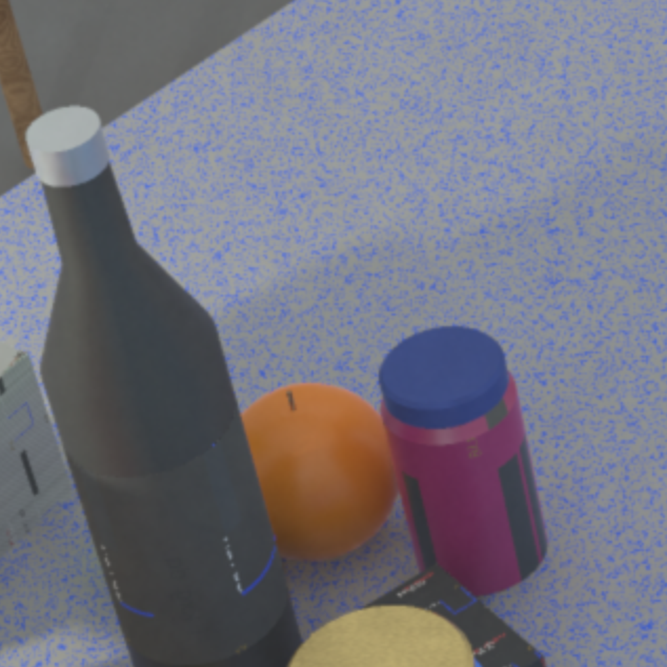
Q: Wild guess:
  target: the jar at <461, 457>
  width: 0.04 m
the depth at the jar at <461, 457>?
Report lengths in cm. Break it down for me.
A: Physical size ~ 5.7 cm
Edges: (397, 476), (526, 446)
Size in the image = sqrt((526 - 397)**2 + (476 - 446)**2) = 132 px
Focal length ~ 3380 px
Distance = focal length * physical size / size in the image = 3380 * 5.7 / 132 = 146.0 cm
